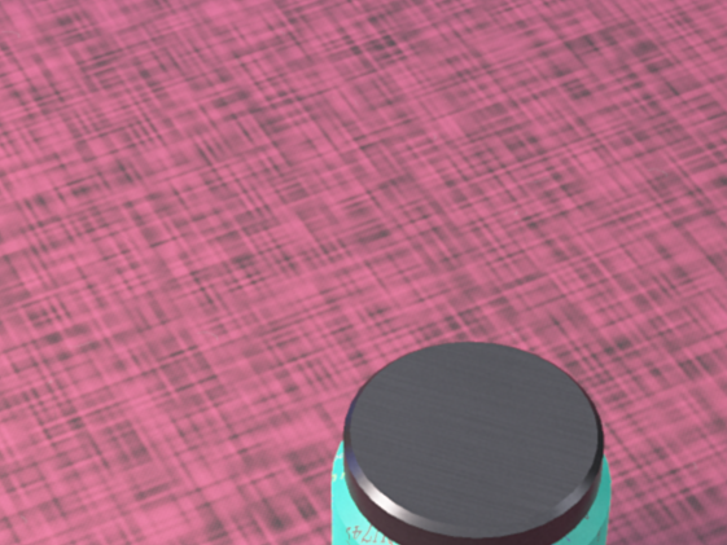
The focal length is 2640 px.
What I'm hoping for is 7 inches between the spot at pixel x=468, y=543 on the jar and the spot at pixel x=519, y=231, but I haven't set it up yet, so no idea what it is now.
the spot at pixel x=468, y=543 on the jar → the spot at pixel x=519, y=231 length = 9.2 inches
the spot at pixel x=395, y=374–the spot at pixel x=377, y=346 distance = 5.6 inches
